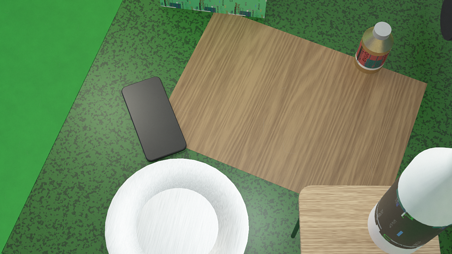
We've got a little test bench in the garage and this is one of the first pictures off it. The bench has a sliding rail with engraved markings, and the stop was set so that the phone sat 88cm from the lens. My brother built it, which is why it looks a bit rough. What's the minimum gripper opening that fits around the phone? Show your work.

Distance ≈ 88.0 cm (your figure)
Edges: (133, 126), (173, 111)
Span in the image = √((173 - 133)² + (126 - 111)²) = 43 px
Focal length ≈ 610 px
Physical span = distance · span in the image / focal length = 88.0 · 43 / 610 = 6.2 cm
